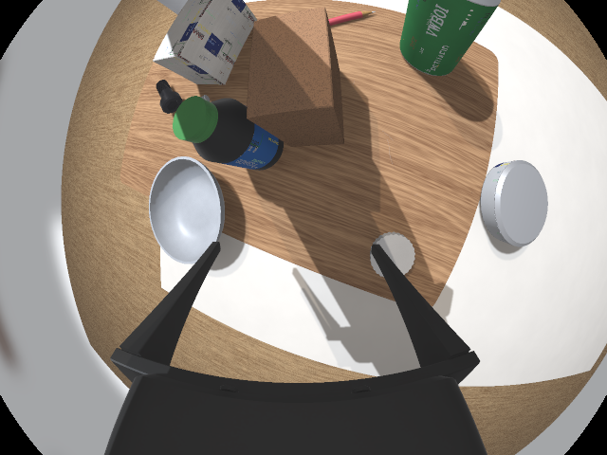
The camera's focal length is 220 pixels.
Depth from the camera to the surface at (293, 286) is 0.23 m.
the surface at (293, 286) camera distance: 0.23 m.
